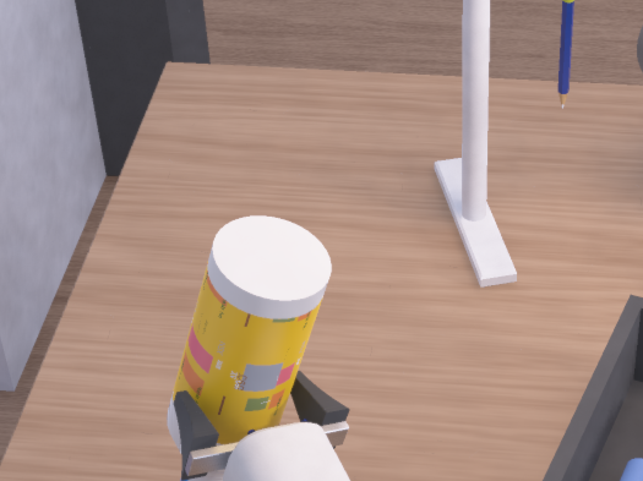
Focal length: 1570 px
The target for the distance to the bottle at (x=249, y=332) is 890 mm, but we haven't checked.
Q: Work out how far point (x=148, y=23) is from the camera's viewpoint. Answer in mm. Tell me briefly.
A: The distance between the lens and point (x=148, y=23) is 2283 mm.
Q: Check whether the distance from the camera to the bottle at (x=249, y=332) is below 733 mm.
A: No
